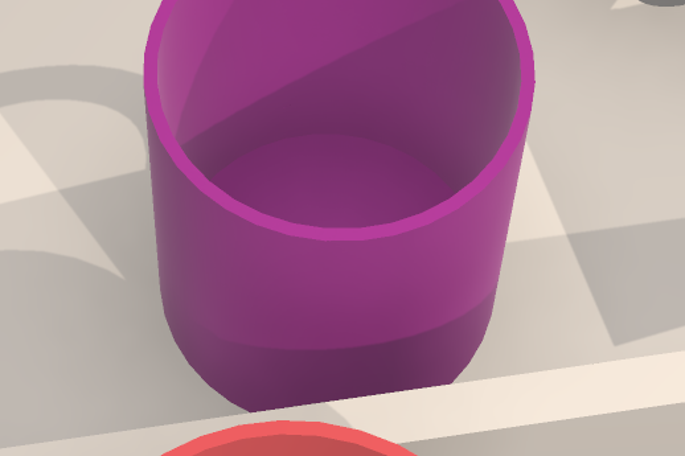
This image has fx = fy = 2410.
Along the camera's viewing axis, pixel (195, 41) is 555 mm out.
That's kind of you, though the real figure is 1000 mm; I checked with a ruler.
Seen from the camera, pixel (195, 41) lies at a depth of 1000 mm.
